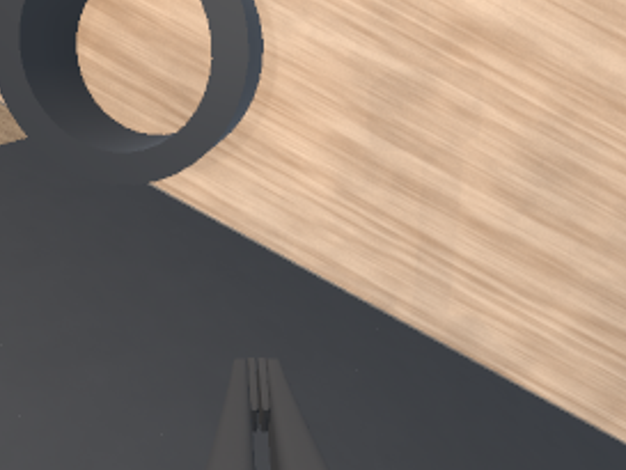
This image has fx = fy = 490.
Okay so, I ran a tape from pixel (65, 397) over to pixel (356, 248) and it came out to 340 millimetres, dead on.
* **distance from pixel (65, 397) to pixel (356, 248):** 340 millimetres
